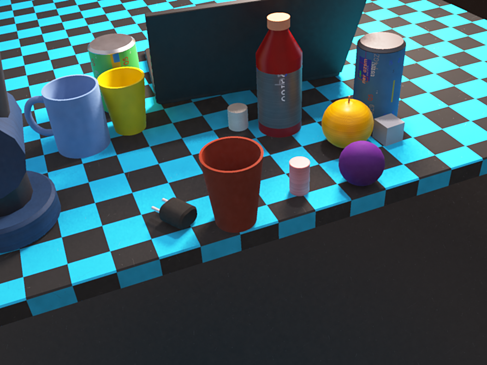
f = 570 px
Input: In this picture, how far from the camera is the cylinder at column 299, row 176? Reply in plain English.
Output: The distance between the lens and the cylinder at column 299, row 176 is 696 mm.
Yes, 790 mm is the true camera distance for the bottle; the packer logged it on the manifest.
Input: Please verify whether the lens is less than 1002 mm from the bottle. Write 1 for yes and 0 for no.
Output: 1
